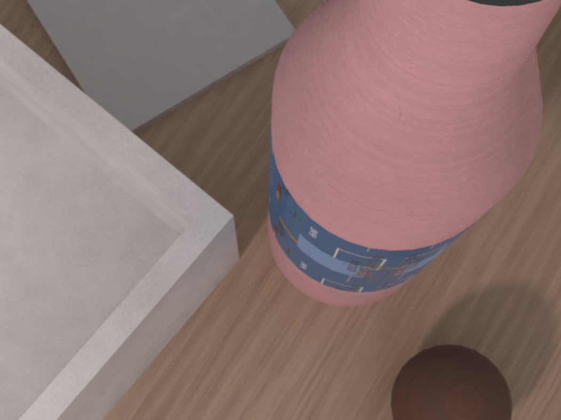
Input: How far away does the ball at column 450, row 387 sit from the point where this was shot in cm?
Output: 27.8
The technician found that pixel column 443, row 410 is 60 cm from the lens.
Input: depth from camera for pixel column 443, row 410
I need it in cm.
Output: 60
